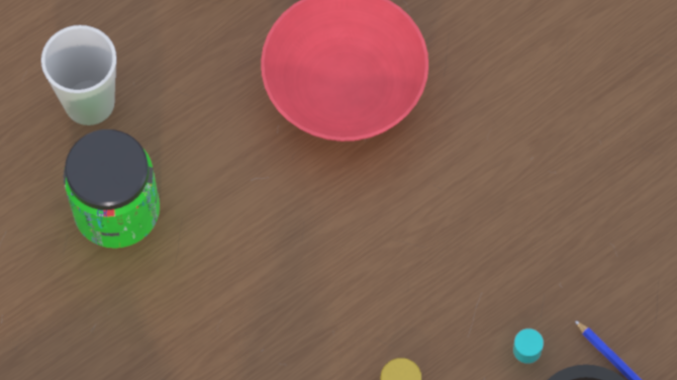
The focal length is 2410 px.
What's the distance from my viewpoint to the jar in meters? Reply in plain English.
Roughly 2.17 metres from the viewpoint.
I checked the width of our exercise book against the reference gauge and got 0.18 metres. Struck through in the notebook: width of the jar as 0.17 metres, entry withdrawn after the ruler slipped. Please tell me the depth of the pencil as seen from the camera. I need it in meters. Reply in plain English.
2.21 metres from the camera.
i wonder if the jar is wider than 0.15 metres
no
